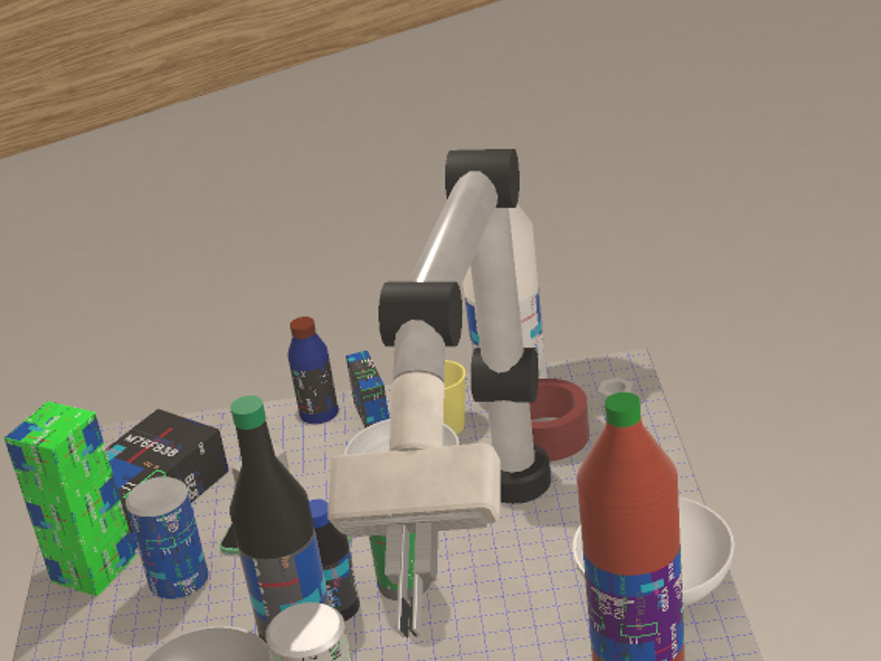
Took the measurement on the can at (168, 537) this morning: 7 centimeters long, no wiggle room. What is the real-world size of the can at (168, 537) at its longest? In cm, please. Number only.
7
